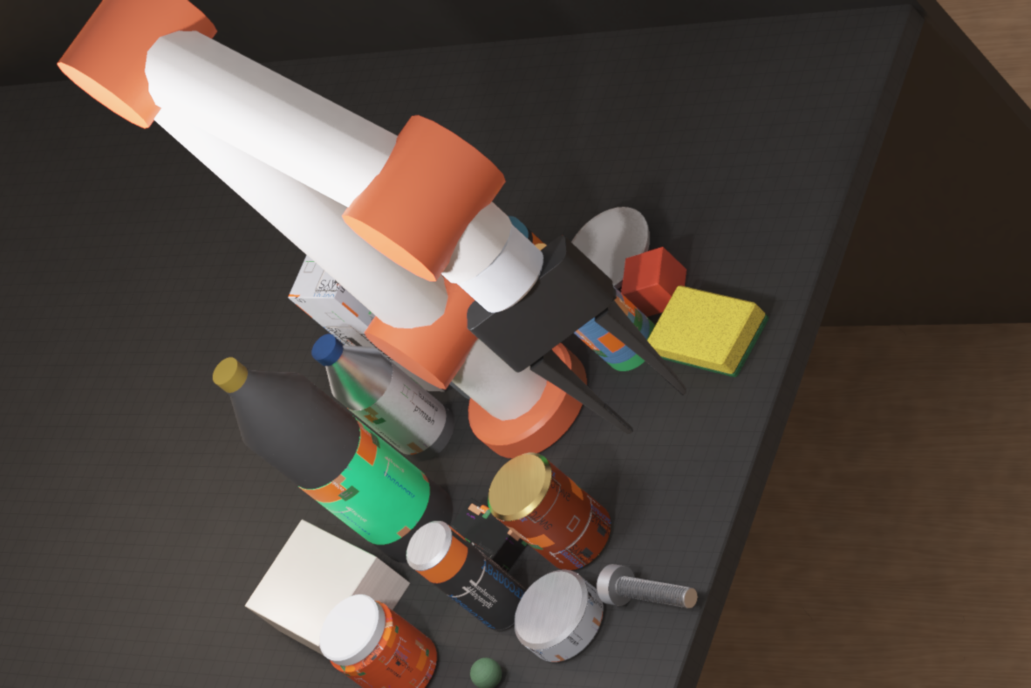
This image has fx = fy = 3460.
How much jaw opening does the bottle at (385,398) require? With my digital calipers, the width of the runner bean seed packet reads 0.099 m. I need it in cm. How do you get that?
Distance ≈ 349.5 cm
Edges: (360, 418), (400, 369)
Size in the image = √((400 - 360)² + (418 - 369)²) = 63 px
Physical size = distance · size in the image / focal length = 349.5 · 63 / 3460 = 6.4 cm
